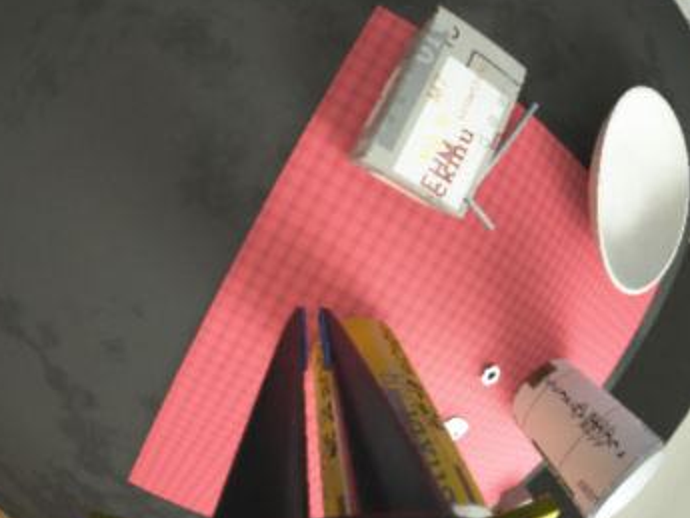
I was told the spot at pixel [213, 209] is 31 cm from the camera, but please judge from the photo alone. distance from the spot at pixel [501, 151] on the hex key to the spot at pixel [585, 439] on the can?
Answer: Roughly 18.5 cm.
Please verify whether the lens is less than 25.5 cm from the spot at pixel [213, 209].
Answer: Yes.
